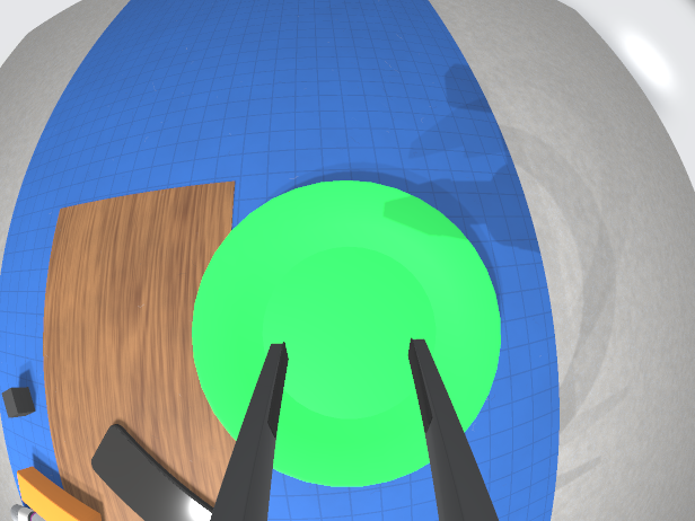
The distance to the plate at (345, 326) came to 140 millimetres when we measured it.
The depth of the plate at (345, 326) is 140 millimetres.
